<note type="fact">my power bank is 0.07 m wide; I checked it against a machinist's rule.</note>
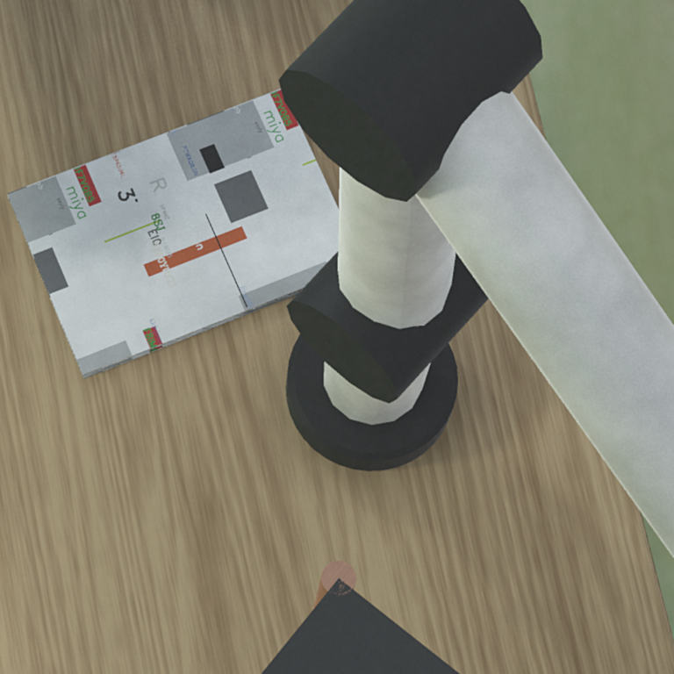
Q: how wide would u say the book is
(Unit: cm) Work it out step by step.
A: Distance from the camera ≈ 164.5 cm
Opposite edges: (148, 139), (221, 324)
Size in pixels = √((221 − 148)² + (324 − 139)²) = 199 px
Focal length ≈ 2460 px
Physical size = distance from the camera × size in pixels ÷ focal length = 164.5 × 199 ÷ 2460 = 13.3 cm
